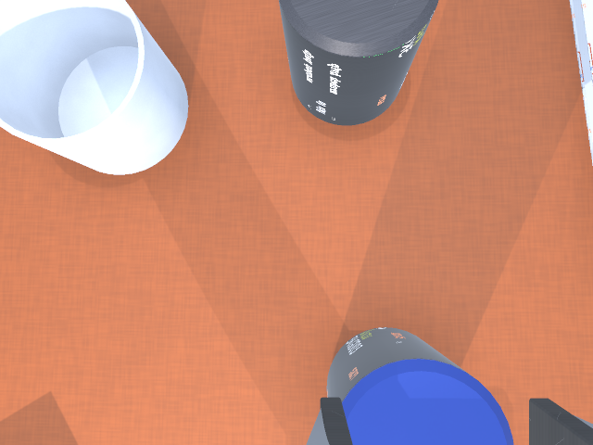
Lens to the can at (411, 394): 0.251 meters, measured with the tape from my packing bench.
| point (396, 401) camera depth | 0.251 meters. |
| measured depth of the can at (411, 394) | 0.251 meters. |
